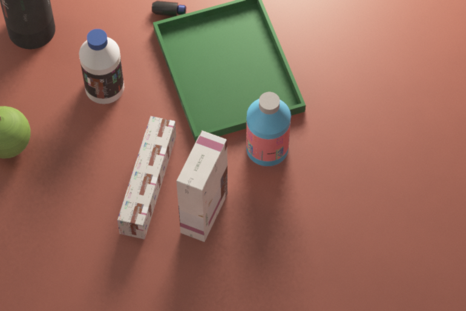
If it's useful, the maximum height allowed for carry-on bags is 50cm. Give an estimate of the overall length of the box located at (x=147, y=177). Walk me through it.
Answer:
Distance: about 201.0 cm
Opposite edges: (129, 235), (164, 119)
Span in pixels = sqrt((164 - 129)^2 + (235 - 119)^2) = 121 px
Focal length: about 1360 px
Physical span = distance * span in pixels / focal length = 201.0 * 121 / 1360 = 17.9 cm
